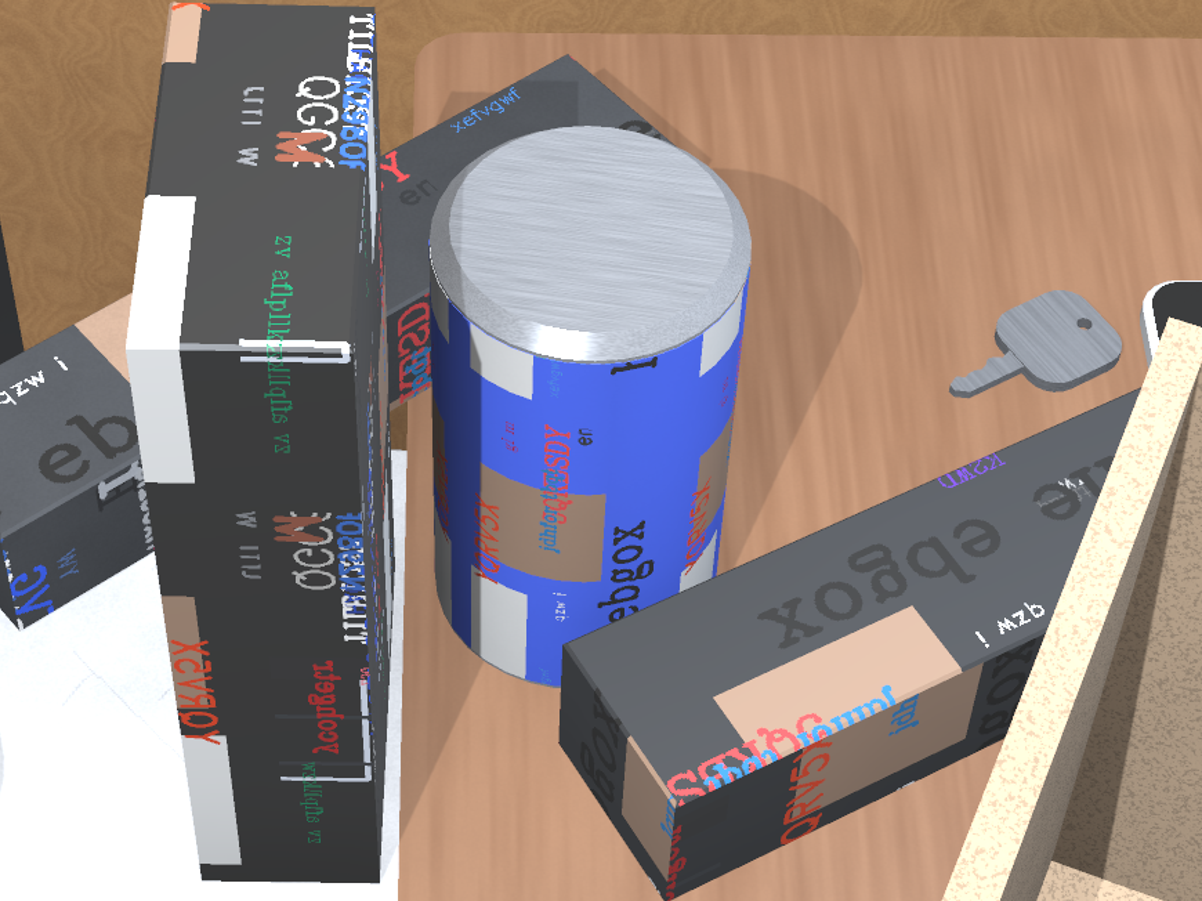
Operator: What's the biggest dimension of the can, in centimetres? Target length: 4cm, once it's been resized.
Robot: approximately 11cm
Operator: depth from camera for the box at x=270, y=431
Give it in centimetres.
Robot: approximately 51cm
